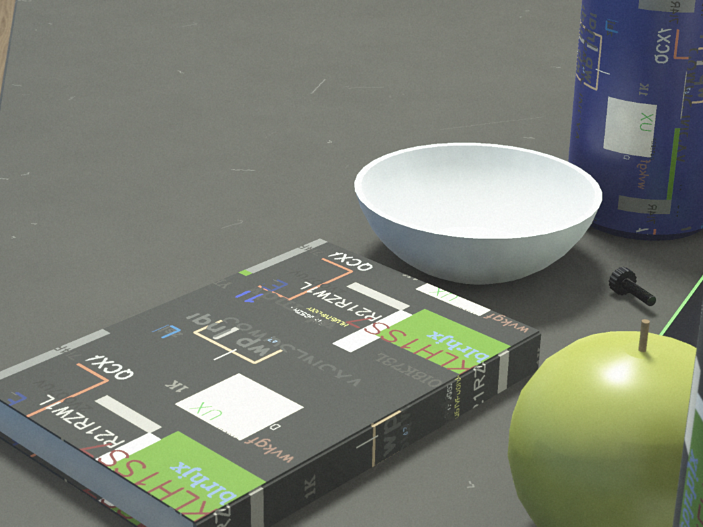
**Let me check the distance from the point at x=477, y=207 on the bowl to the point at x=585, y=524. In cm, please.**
28.7

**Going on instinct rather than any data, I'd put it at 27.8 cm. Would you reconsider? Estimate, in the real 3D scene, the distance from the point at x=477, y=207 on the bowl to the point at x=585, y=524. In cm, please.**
28.7

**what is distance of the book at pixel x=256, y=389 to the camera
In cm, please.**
53.6

